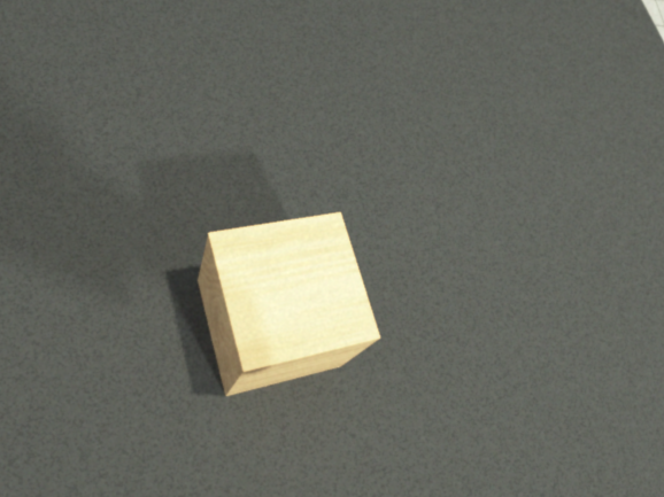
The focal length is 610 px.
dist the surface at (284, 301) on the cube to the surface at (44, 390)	9 cm.
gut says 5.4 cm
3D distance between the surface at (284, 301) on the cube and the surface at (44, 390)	9 cm.
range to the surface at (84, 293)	22.6 cm.
